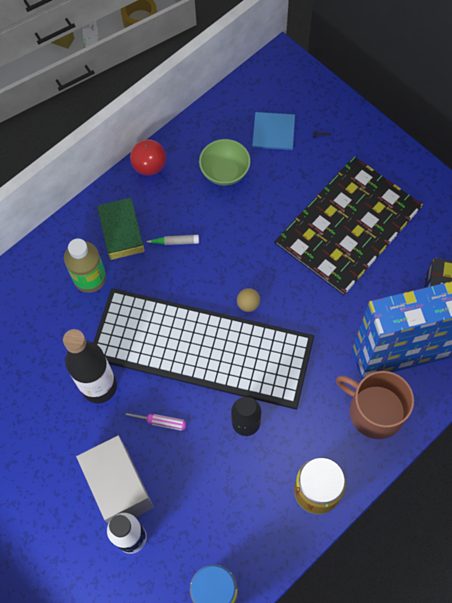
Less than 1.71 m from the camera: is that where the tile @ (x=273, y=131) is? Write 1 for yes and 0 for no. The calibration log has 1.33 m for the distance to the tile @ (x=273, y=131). 1
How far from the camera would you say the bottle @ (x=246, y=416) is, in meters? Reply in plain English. 1.09 m.
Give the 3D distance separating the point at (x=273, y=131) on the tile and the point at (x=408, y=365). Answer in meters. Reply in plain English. 0.42 m
